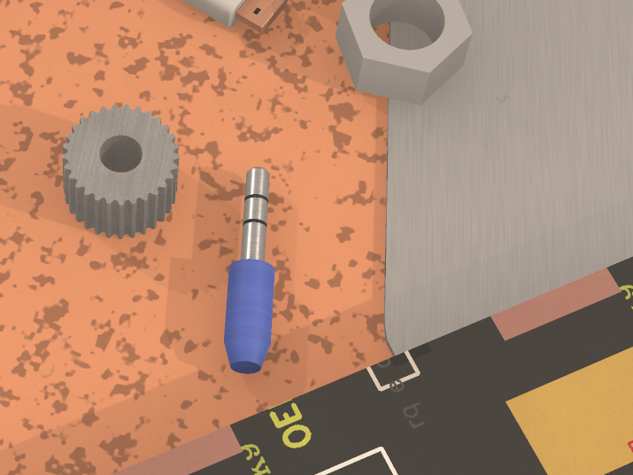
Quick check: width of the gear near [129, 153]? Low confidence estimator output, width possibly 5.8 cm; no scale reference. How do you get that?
Depth ≈ 49.6 cm
Opposite edges: (63, 167), (177, 175)
Size in the image = √((177 − 63)² + (175 − 167)²) = 114 px
Focal length ≈ 1900 px
Real size = depth × size in the image / focal length = 49.6 × 114 / 1900 = 3.0 cm
